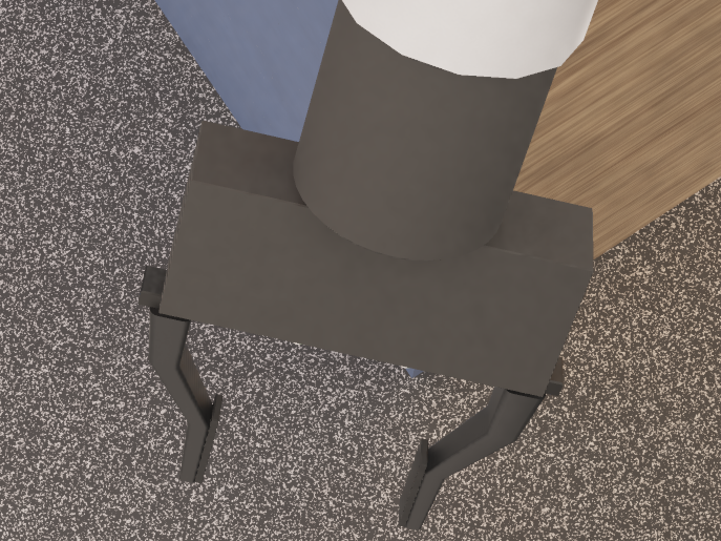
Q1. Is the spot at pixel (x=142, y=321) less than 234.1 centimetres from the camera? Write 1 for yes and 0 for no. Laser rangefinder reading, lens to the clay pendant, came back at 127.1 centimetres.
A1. 1

